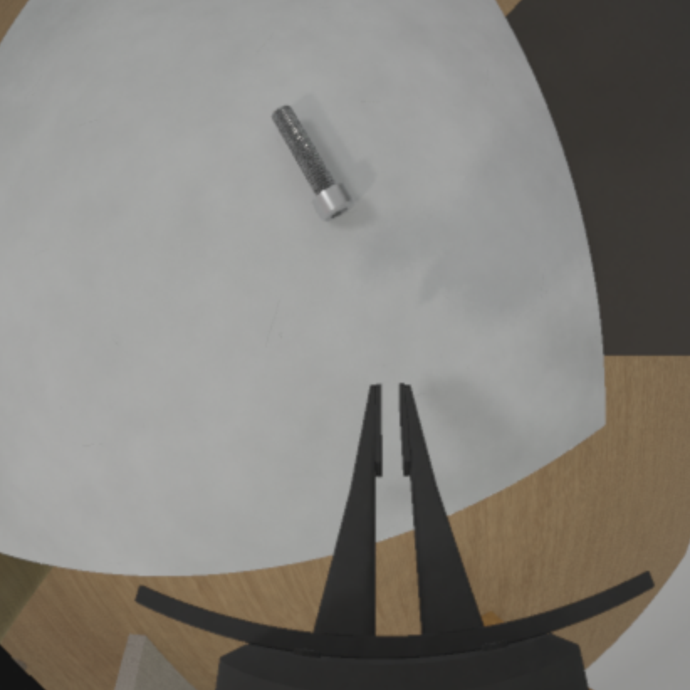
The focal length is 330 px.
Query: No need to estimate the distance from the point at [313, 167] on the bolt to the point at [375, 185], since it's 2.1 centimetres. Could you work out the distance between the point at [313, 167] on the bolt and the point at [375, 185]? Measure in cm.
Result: 2.1 centimetres.
